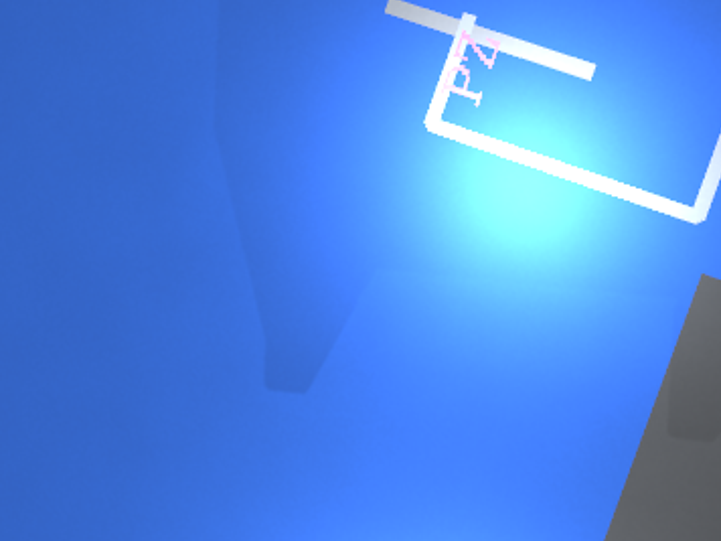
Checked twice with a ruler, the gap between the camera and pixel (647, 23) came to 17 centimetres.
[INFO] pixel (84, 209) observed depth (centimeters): 19
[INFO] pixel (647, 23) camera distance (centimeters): 17
